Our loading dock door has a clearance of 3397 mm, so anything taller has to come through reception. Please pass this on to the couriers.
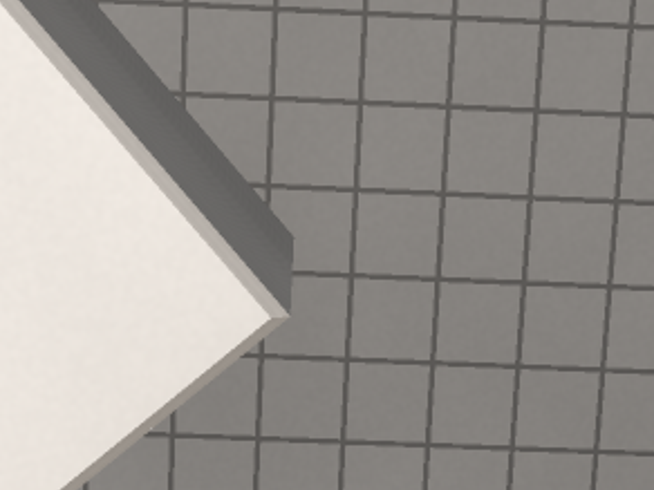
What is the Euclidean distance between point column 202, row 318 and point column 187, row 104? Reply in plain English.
The distance is about 40 mm.

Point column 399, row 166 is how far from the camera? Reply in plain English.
About 142 mm from the camera.

